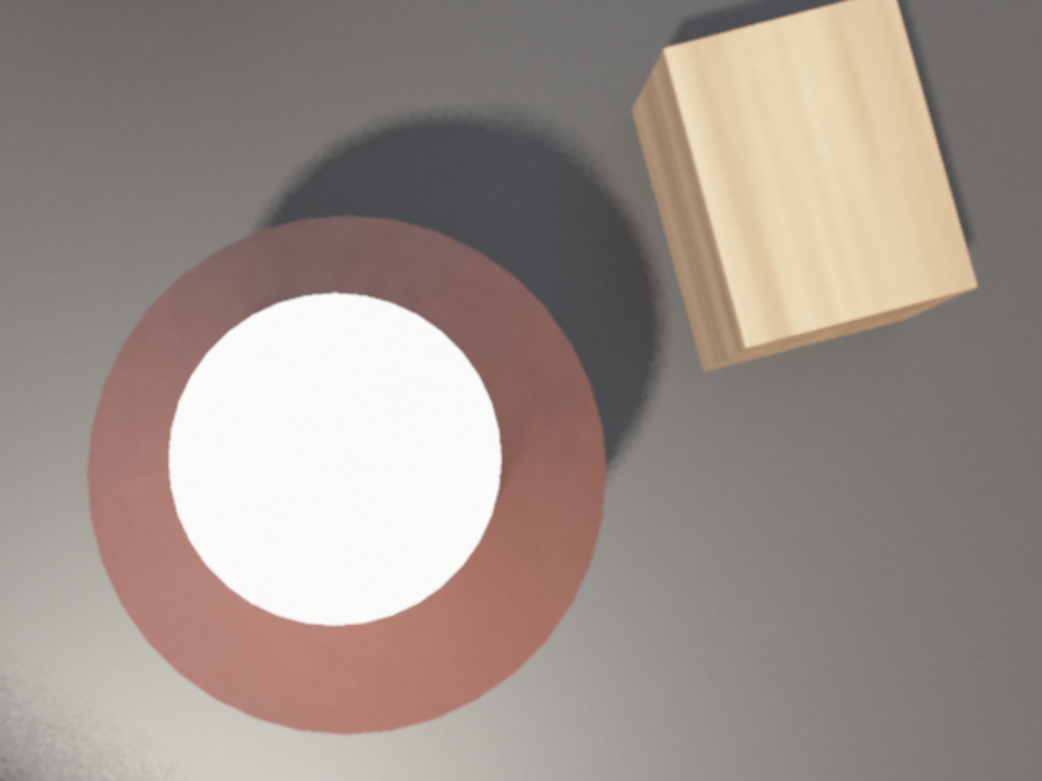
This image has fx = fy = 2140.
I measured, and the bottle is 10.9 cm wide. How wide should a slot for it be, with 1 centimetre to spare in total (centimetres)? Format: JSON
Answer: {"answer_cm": 11.9}
